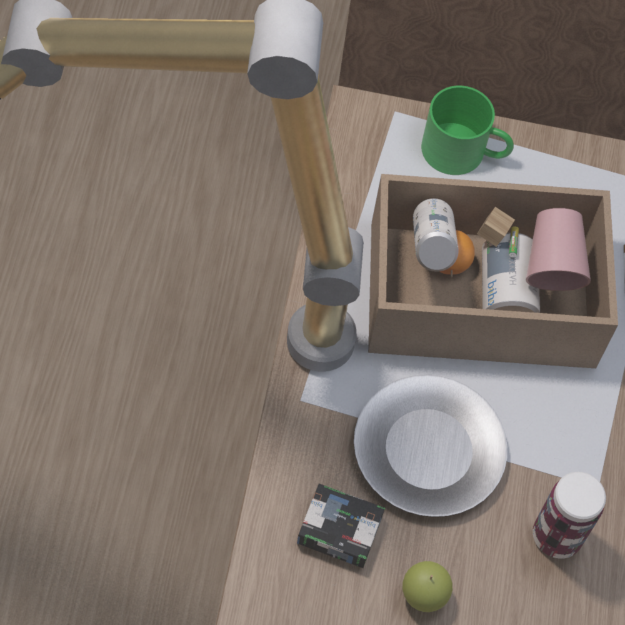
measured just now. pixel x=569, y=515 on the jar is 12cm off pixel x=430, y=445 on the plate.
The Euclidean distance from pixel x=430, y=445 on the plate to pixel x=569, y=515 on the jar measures 12cm.
